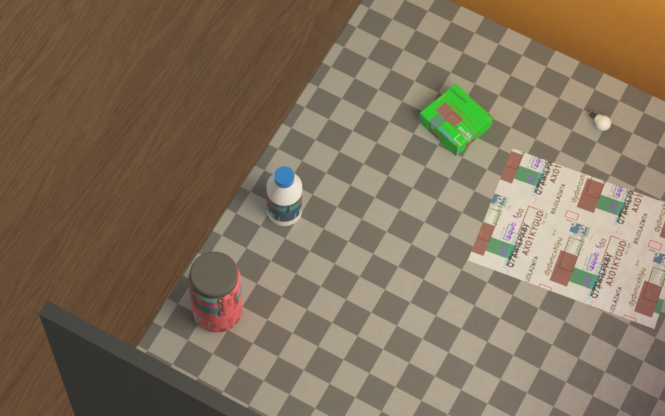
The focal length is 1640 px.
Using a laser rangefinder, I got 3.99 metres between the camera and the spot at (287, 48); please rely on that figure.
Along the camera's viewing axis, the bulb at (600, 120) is 2.8 metres out.
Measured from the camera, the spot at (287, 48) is 3.99 metres away.
